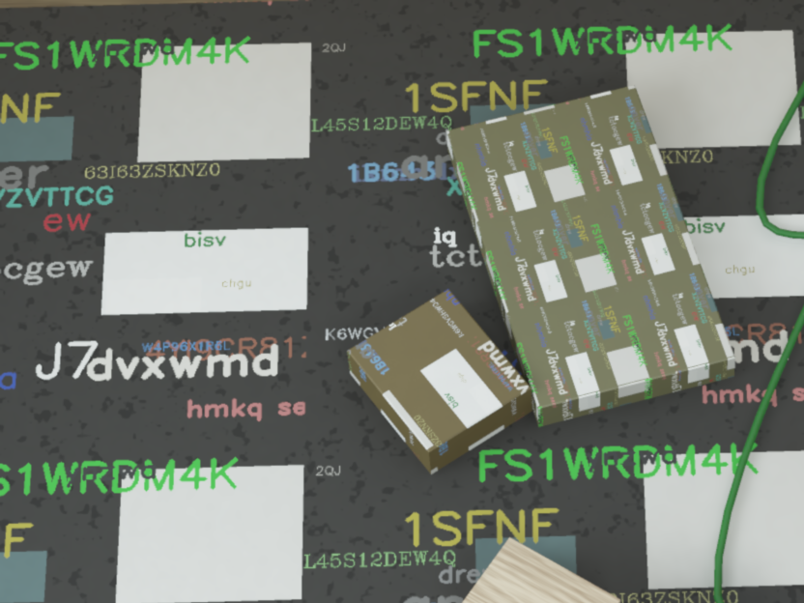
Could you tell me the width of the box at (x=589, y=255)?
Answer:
0.12 metres, roughly.
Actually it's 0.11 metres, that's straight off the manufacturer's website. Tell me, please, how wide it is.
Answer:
0.11 metres wide.
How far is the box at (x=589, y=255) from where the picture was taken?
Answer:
That's 1.73 metres.
